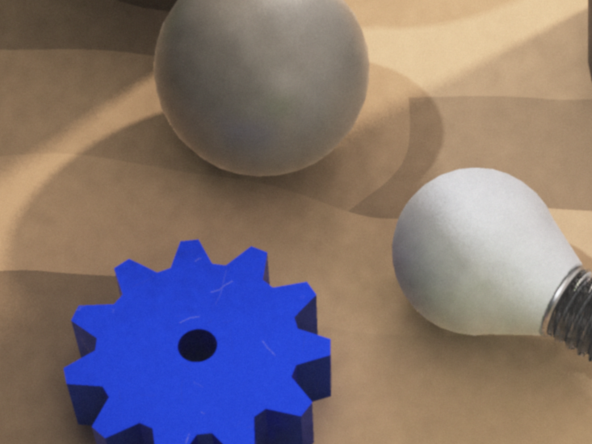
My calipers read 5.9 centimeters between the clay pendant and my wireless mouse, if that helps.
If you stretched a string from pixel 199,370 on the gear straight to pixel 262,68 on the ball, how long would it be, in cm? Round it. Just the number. 5
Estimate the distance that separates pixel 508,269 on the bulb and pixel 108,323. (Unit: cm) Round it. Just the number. 7
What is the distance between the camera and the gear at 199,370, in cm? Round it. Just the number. 25
